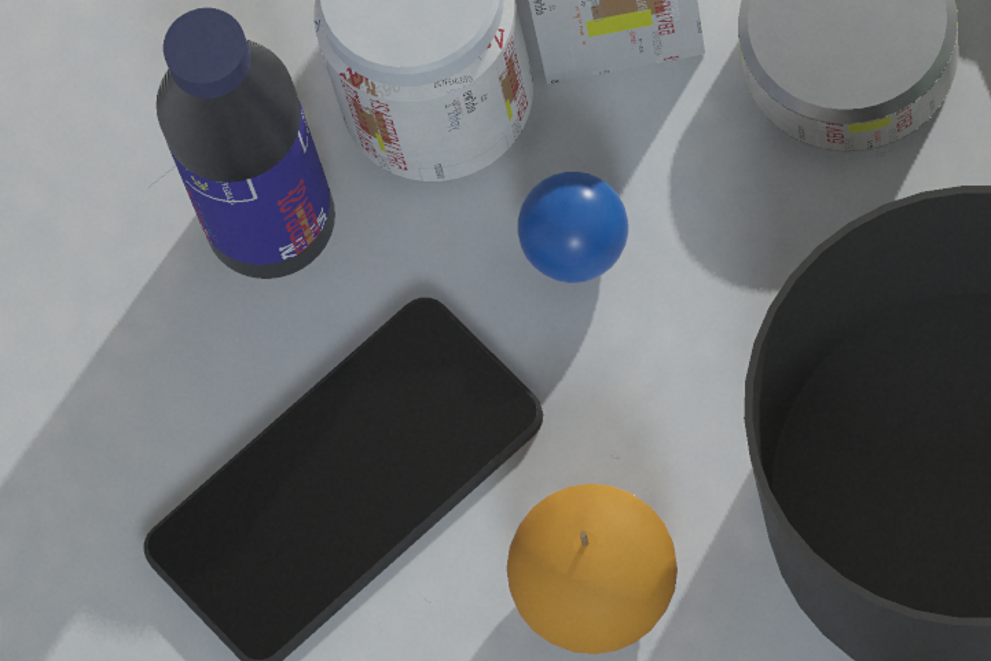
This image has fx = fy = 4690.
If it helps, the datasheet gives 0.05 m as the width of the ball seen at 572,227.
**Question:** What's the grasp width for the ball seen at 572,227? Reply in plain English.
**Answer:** 0.05 m

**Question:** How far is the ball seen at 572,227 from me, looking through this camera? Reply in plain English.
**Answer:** The camera is 2.12 m from the ball seen at 572,227.

